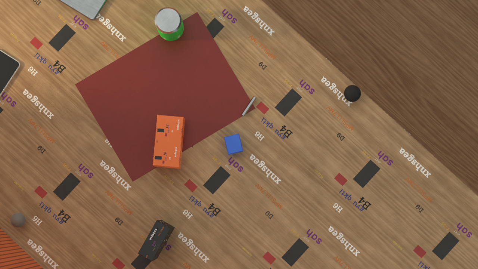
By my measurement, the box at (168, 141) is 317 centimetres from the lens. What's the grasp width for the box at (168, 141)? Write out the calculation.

Depth = 317.0 cm (given)
Edges: (155, 140), (182, 143)
Span in the image = √((182 − 155)² + (143 − 140)²) = 27 px
Focal length ≈ 1130 px
Actual span = depth × span in the image / focal length = 317.0 × 27 / 1130 = 7.6 cm
